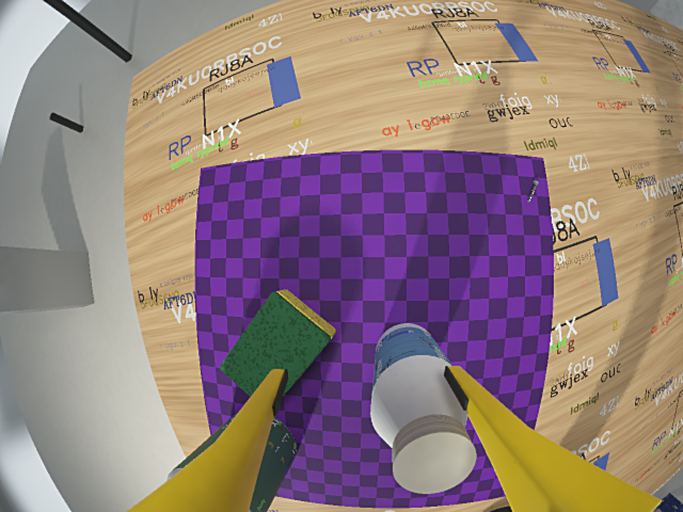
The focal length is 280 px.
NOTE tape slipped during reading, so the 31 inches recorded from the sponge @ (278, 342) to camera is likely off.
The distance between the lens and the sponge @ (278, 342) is 8 inches.
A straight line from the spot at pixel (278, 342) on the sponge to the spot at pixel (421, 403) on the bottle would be 5 inches long.
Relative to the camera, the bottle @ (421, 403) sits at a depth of 4 inches.
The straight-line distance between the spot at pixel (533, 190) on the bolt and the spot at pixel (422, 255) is 5 inches.
